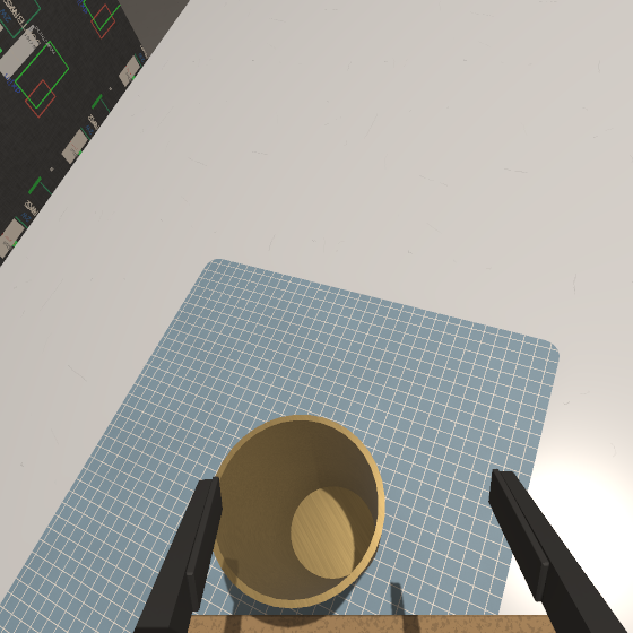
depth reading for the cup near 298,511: 13 inches
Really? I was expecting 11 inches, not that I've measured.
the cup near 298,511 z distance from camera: 13 inches
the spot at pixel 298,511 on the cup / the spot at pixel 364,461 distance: 4 inches
